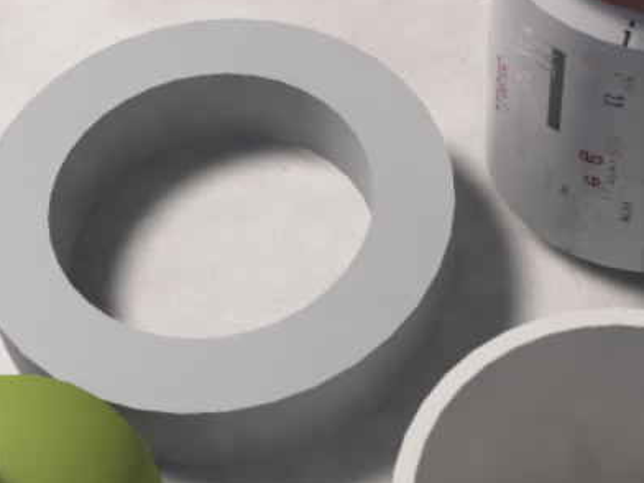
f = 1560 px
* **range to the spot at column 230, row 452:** 34.3 cm
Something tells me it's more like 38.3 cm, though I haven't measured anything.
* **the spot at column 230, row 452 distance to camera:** 34.3 cm
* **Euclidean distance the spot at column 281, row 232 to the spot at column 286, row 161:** 2.2 cm
